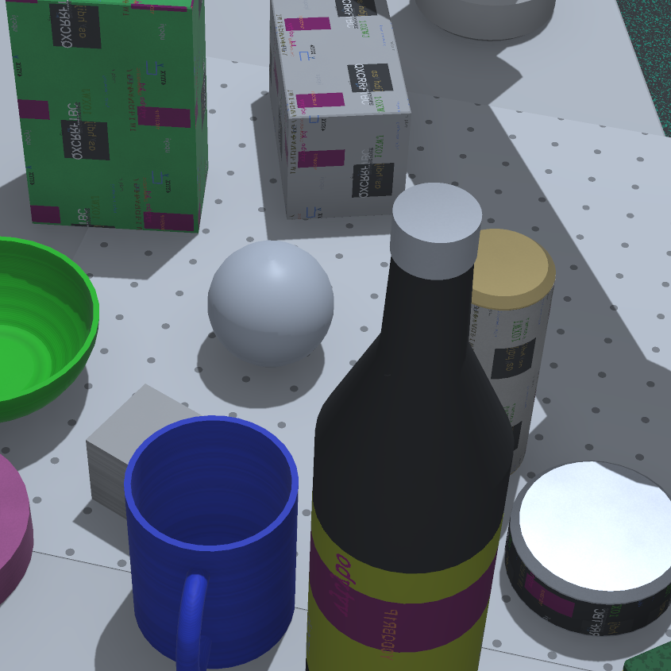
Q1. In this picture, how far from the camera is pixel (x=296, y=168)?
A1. I'd estimate 100.2 centimeters.

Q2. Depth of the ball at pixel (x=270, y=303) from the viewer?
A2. 90.2 centimeters, roughly.

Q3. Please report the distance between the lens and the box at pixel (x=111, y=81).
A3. The camera is 94.2 centimeters from the box at pixel (x=111, y=81).

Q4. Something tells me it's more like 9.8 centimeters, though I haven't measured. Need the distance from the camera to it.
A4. Roughly 94.2 centimeters.

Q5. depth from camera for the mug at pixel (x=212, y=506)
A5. 84.9 centimeters, roughly.

